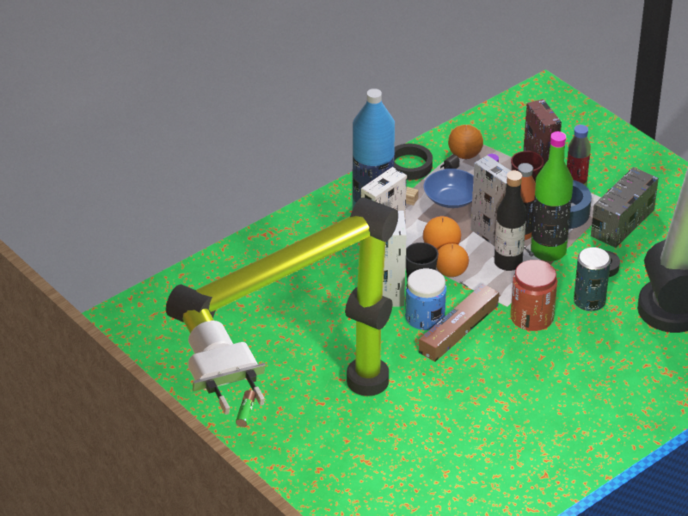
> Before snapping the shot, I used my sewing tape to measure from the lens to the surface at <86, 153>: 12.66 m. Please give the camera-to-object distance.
That's 12.66 m.
